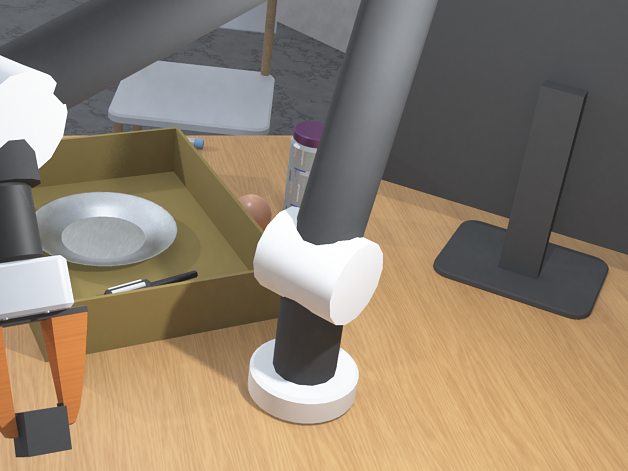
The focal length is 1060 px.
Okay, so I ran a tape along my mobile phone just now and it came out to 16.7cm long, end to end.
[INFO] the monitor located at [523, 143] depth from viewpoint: 140cm.
